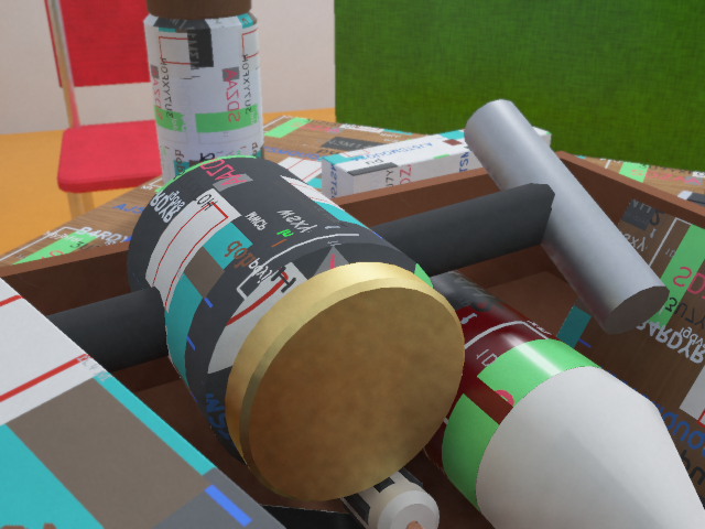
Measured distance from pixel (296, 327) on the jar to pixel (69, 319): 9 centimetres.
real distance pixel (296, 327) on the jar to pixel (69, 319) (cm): 9
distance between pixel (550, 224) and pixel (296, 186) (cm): 9.8
